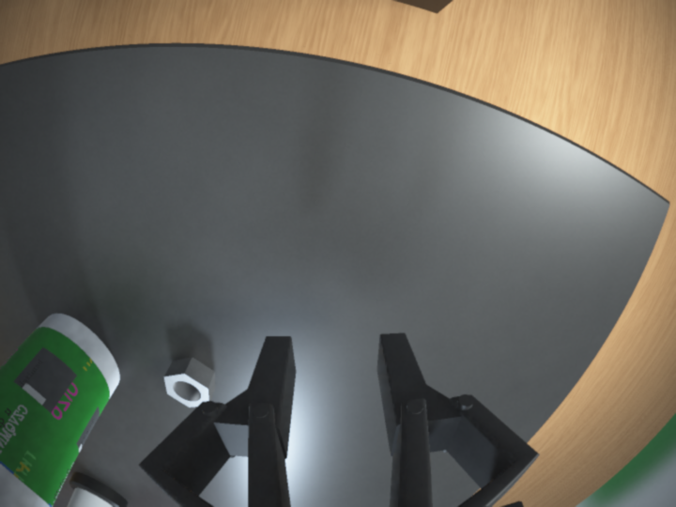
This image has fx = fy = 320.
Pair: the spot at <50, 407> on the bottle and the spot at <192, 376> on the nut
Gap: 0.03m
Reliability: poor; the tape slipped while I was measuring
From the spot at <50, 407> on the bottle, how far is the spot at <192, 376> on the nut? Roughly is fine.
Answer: 0.08m
